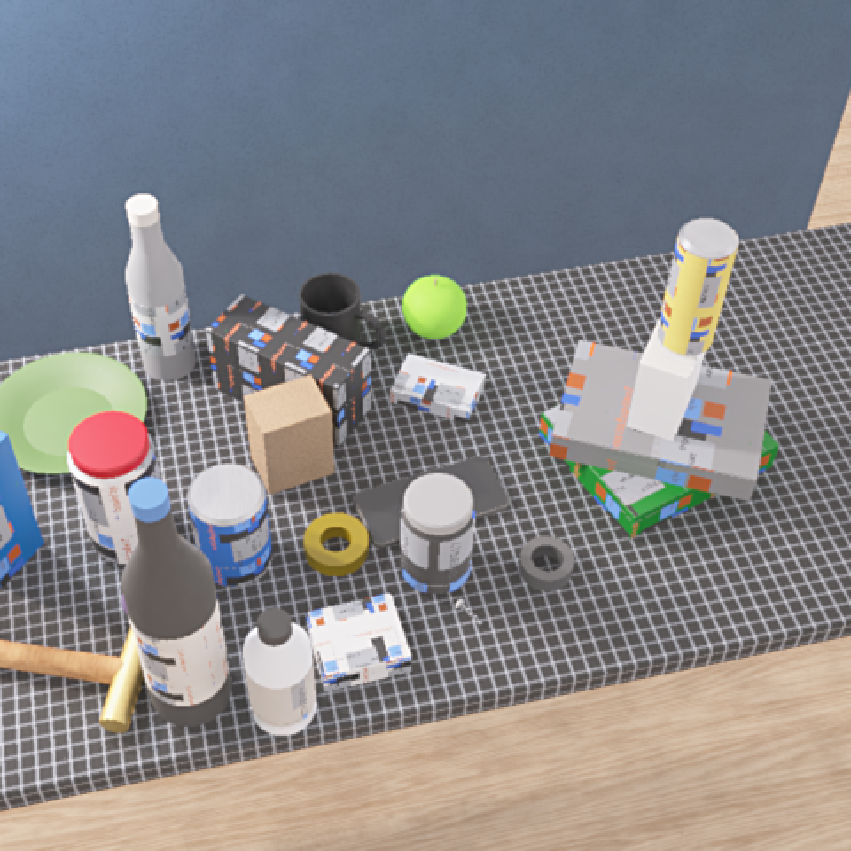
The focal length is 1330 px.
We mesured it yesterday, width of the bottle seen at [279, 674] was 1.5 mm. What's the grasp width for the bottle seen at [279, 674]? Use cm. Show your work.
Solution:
1.5 mm can't be right, so I'll go by the picture.
Depth ≈ 114.8 cm
Endpoints: (246, 674), (312, 668)
Apparent span = √((312 - 246)² + (674 - 668)²) = 66 px
True span = depth × apparent span / focal length = 114.8 × 66 / 1330 = 5.7 cm
